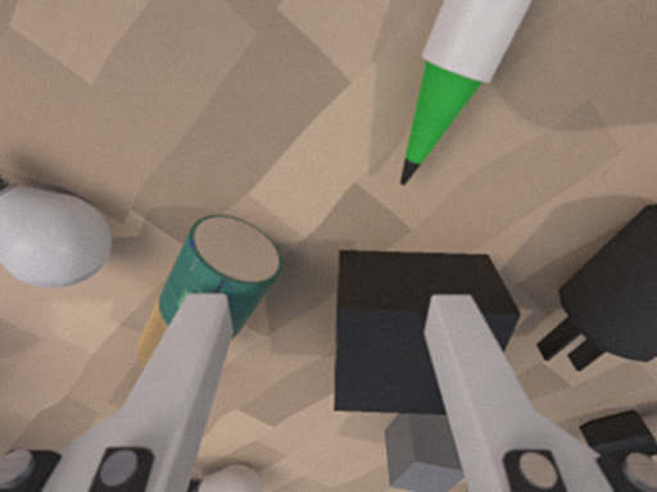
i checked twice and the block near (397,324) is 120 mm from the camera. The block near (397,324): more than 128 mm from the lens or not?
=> no
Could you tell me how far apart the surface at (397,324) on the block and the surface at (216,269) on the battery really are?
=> 59 mm
